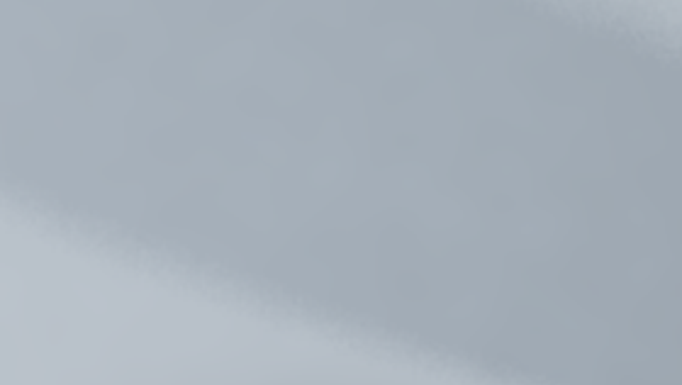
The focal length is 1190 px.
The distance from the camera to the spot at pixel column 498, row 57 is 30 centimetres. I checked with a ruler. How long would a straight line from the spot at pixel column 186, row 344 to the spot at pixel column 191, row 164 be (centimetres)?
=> I get 6.7 centimetres.
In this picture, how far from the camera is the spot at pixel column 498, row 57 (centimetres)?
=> It's 30 centimetres away.
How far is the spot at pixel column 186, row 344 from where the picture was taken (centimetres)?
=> That's 37.9 centimetres.
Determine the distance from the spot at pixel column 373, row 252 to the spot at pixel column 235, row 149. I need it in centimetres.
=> It comes to 4.8 centimetres.
